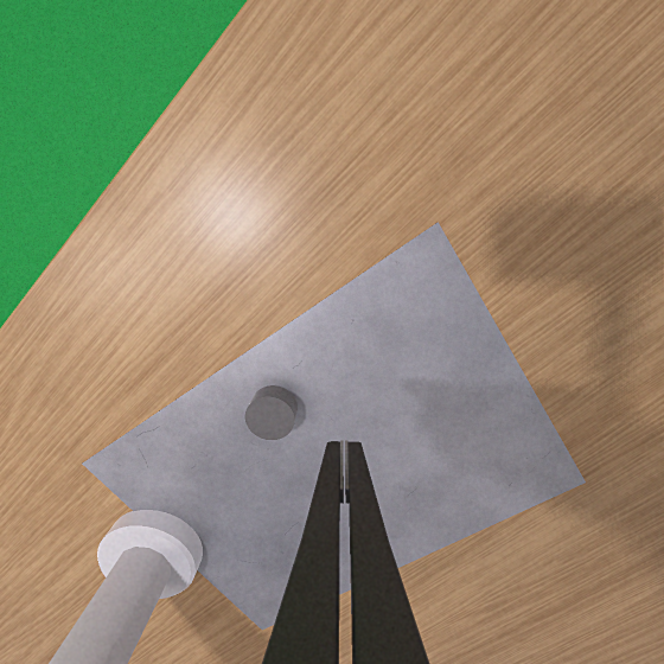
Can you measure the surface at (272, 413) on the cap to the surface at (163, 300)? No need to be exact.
Around 0.12 m
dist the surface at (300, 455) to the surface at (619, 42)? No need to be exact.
Around 0.34 m
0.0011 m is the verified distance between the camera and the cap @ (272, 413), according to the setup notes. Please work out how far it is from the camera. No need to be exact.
About 0.25 m, going by the photo. Is 0.0011 m a typo?
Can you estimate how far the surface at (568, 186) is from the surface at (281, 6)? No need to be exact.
Around 0.2 m
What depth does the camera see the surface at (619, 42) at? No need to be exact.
Around 0.19 m
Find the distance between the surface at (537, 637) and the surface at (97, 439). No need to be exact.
Around 0.48 m
